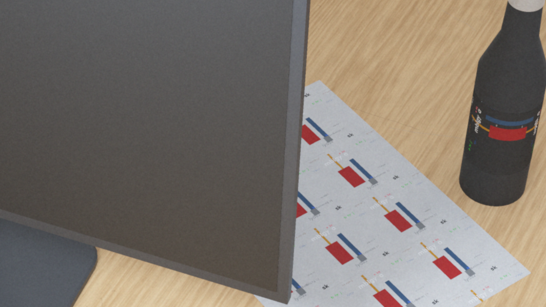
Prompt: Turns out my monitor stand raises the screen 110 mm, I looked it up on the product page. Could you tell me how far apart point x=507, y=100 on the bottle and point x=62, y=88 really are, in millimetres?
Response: 408 mm.

